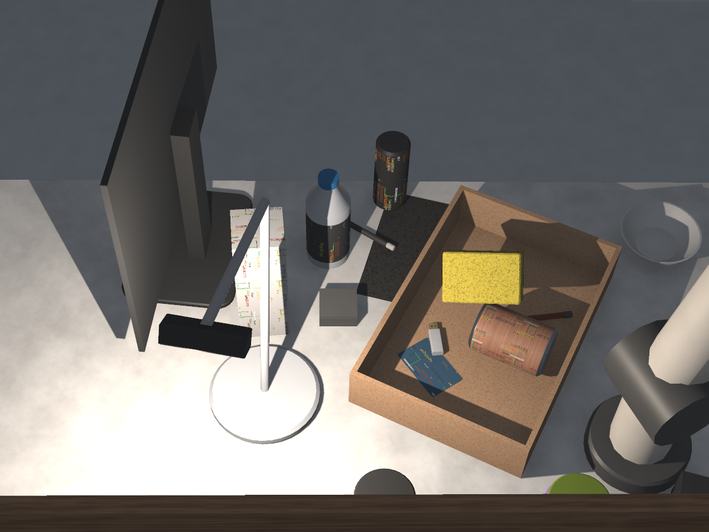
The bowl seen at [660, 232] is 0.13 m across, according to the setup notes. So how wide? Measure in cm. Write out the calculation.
Actual size ≈ 13.0 cm (from the question)
Answer: 13.0 cm
